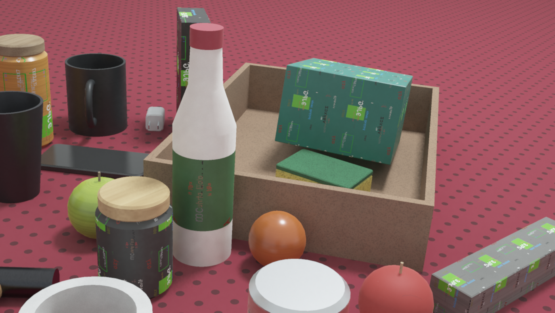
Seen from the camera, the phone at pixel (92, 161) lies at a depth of 0.85 metres.
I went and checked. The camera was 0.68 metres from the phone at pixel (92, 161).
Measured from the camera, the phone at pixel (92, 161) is 0.68 metres away.
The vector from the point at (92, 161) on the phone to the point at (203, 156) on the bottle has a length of 0.23 metres.
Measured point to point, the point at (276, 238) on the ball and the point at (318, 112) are 0.2 metres apart.
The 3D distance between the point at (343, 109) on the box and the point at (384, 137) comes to 0.05 metres.
